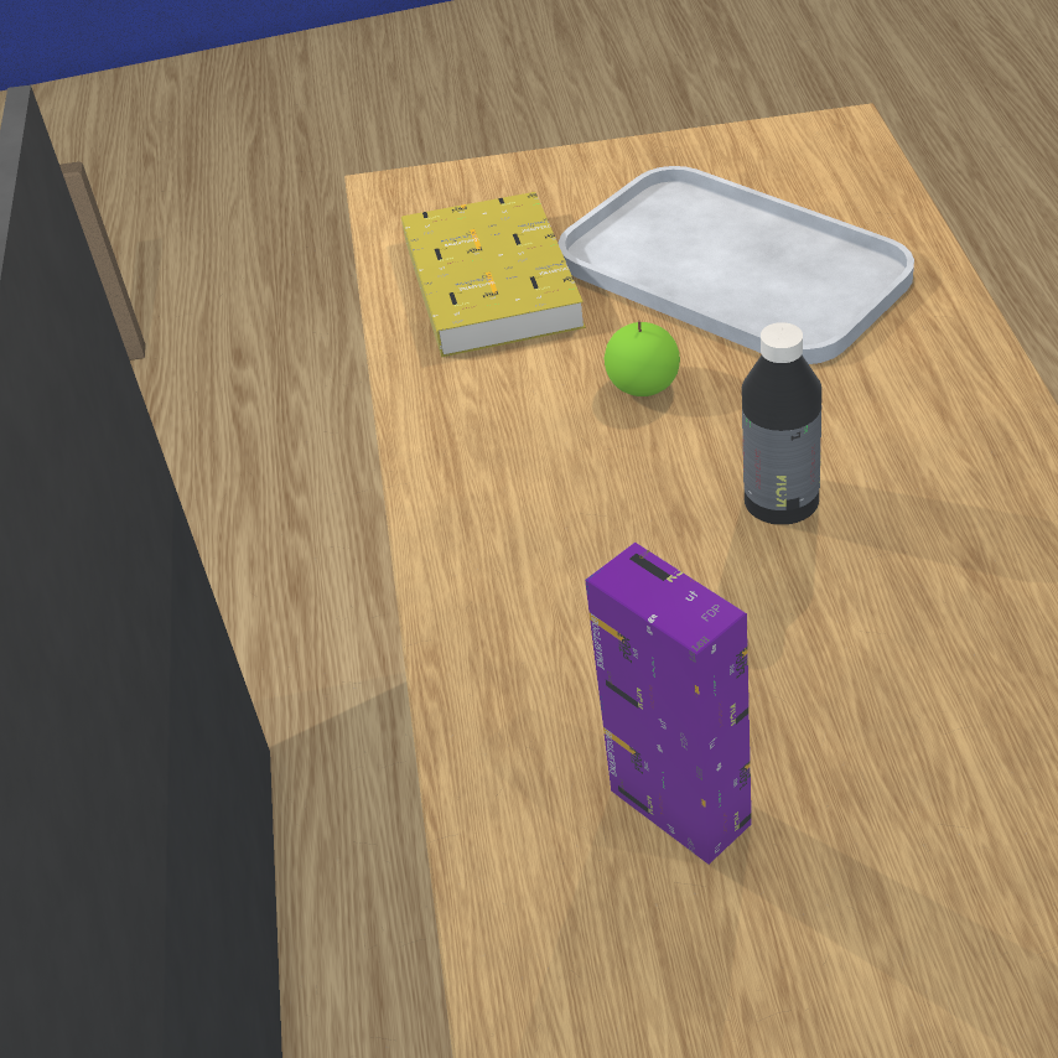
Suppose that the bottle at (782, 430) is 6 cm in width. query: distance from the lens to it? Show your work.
Actual size = 6.0 cm (as stated)
Opposite edges: (742, 423), (820, 423)
Size in pixels = 820 - 742 = 78 px
Focal length ≈ 1590 px
Depth = focal length · actual size / size in pixels = 1590 · 6.0 / 78 = 122.3 cm
